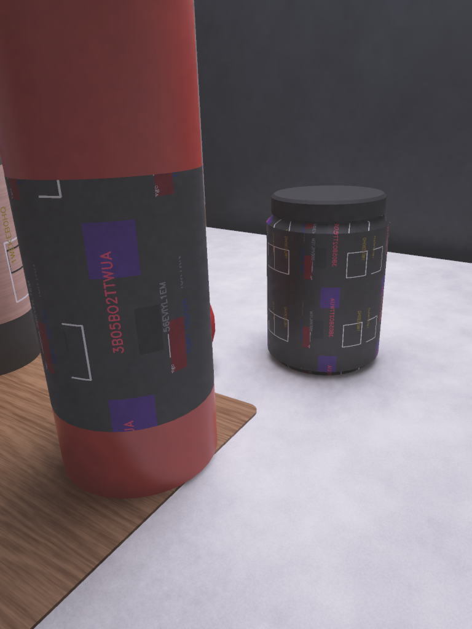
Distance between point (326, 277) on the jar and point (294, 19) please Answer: 538 mm.
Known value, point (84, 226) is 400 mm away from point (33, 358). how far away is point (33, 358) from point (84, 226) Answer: 400 mm.
